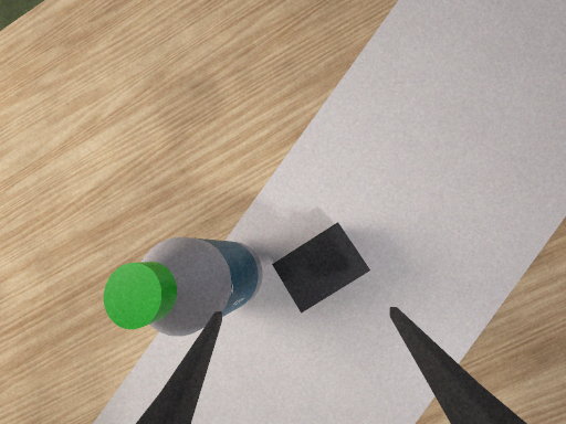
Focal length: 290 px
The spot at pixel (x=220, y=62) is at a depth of 11 inches.
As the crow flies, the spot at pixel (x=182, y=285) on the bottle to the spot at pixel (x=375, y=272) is 6 inches.
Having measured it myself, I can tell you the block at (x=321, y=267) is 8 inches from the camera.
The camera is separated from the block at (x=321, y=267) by 8 inches.
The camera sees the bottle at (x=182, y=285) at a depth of 6 inches.
